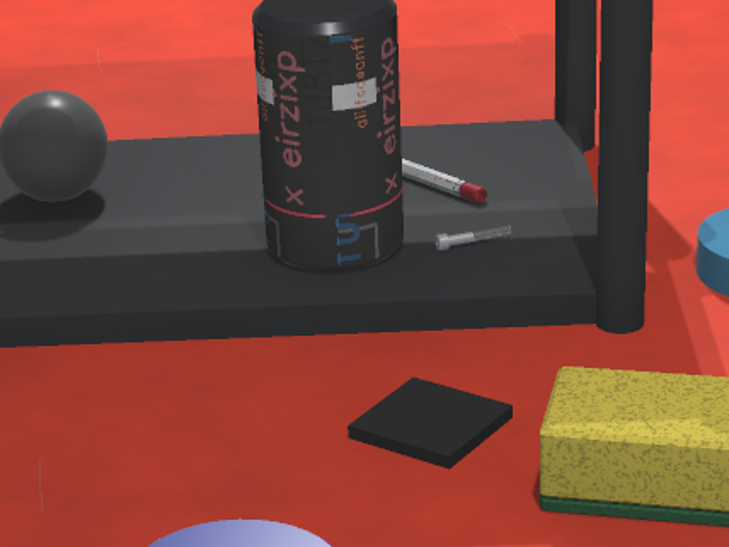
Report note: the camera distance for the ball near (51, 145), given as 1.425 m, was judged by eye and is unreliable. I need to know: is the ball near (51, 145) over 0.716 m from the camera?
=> Yep
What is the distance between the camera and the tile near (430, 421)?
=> Approximately 0.913 m
